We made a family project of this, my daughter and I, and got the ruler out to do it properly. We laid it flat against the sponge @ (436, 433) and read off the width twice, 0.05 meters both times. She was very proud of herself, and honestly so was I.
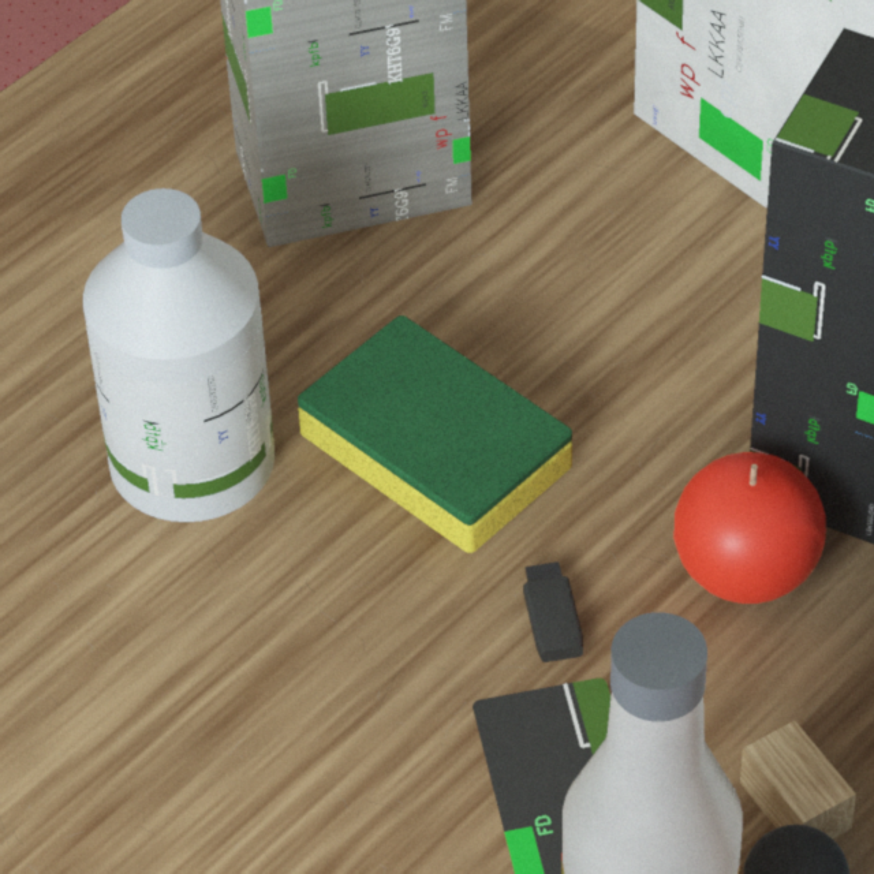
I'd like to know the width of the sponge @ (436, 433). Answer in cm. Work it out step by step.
Physical size = 5.0 cm (from the question)
No estimate is needed, so the answer is 5.0 cm.
